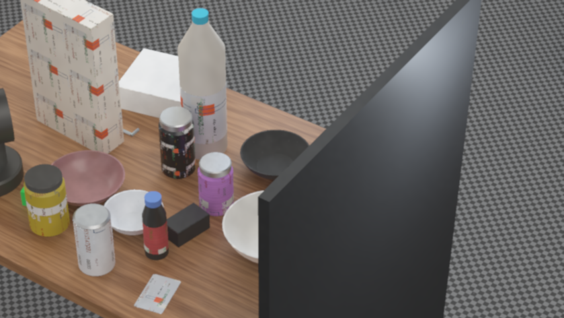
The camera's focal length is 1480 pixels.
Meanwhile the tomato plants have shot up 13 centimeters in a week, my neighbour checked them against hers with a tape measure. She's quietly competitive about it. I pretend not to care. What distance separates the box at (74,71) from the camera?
Estimated at 278 centimeters.
